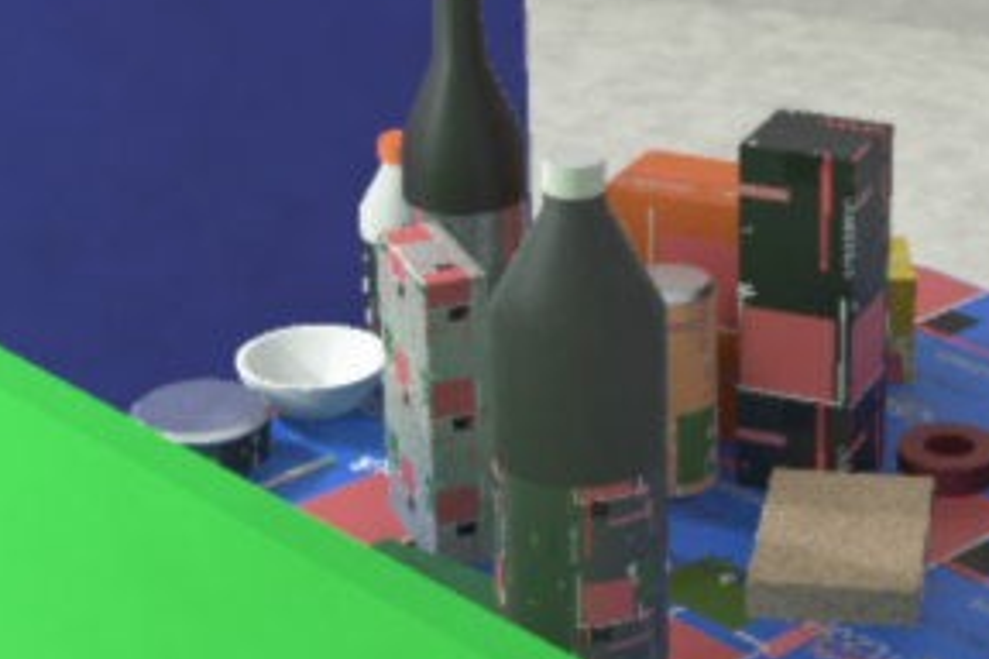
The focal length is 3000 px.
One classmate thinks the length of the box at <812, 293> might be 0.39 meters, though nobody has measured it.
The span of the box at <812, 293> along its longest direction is 0.21 meters.
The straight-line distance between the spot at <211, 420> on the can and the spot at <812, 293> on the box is 0.37 meters.
